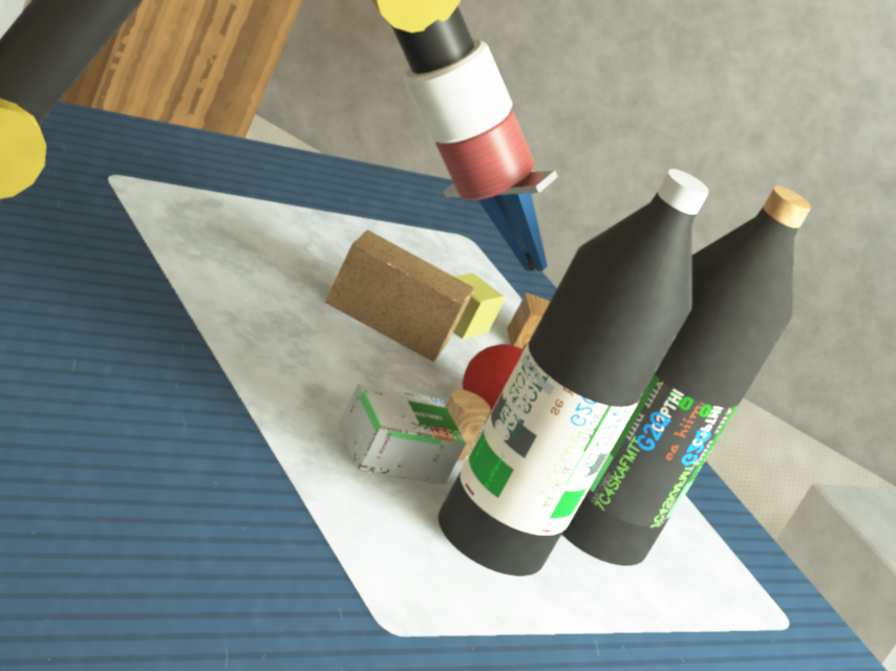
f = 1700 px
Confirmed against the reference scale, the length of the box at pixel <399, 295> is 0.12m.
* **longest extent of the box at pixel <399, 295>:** 0.12m
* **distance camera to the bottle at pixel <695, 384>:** 1.37m
